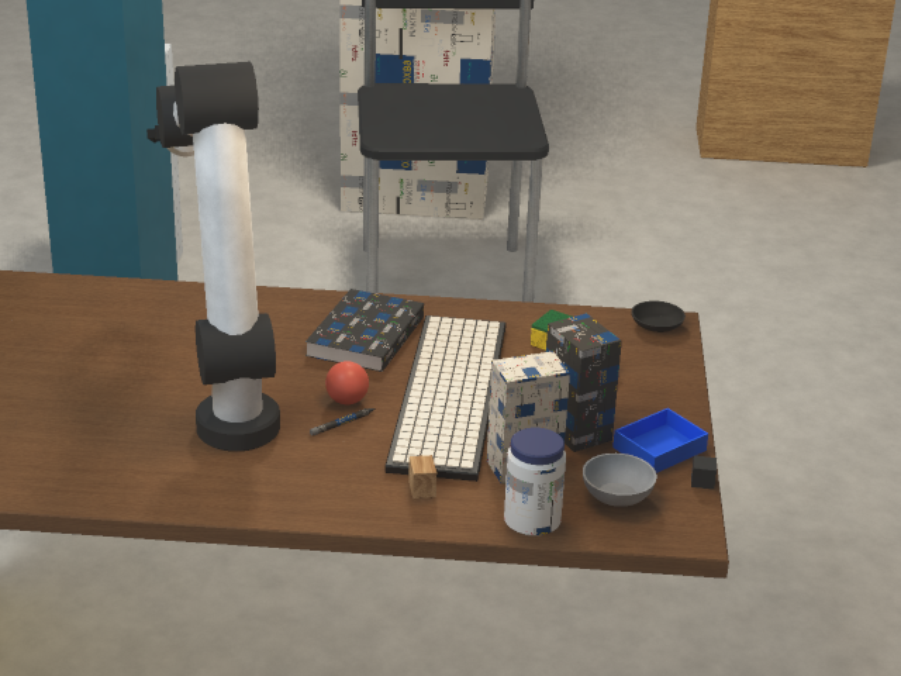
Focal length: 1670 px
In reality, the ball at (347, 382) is 0.06 metres wide.
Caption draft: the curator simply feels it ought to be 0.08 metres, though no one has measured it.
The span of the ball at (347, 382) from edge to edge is 0.06 metres.
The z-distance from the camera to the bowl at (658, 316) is 2.72 metres.
